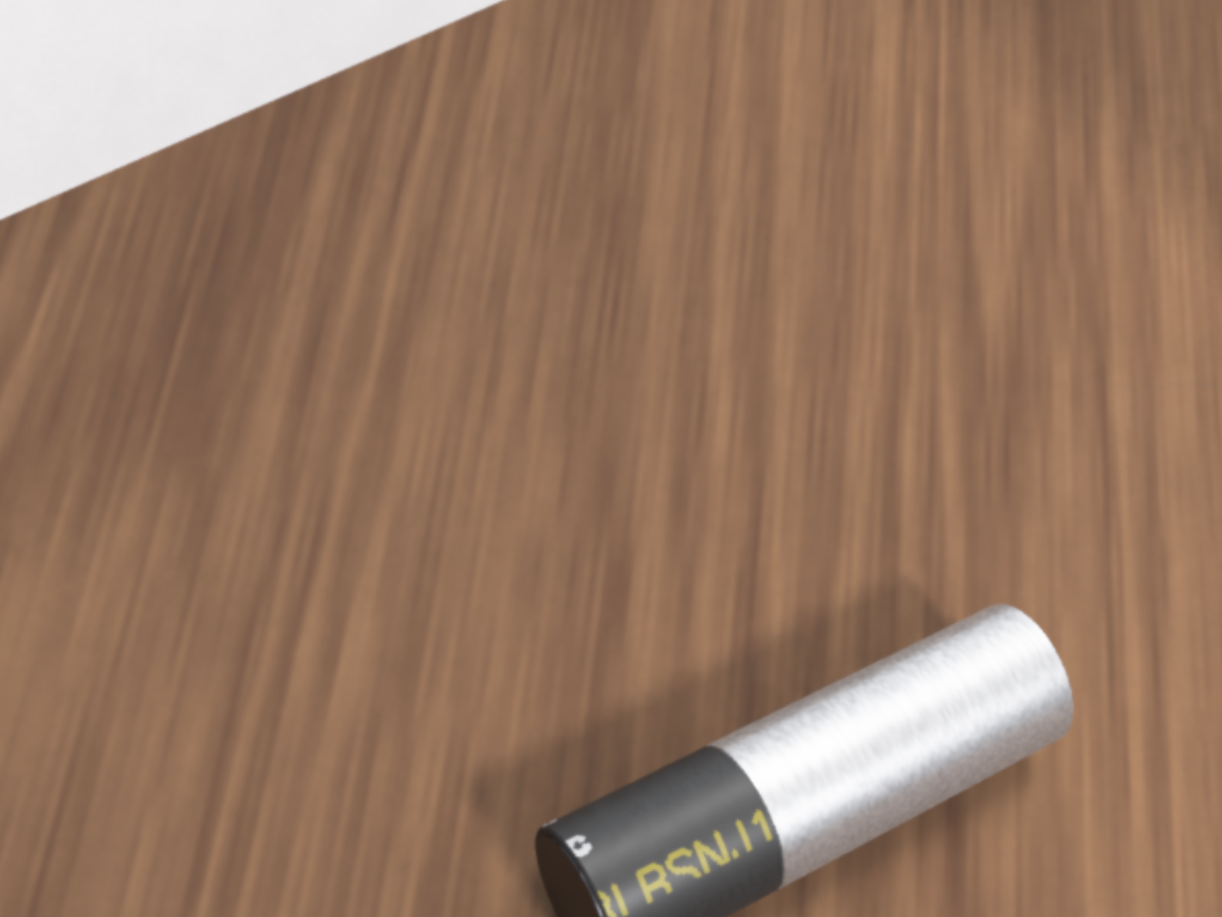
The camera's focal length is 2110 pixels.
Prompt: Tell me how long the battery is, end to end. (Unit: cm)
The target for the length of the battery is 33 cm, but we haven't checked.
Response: about 5.1 cm

